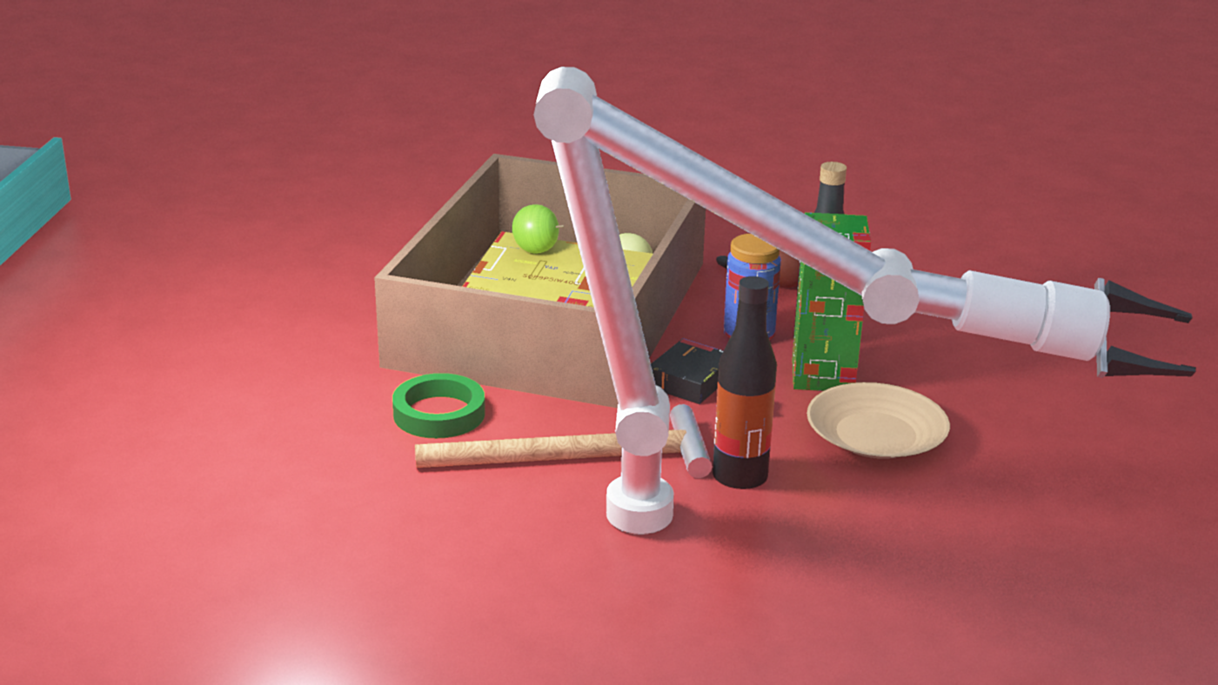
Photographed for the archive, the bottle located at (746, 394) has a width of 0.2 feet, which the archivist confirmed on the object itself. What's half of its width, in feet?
That comes to 0.1 feet.
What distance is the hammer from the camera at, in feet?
The hammer has a depth from the camera of 5.9 feet.
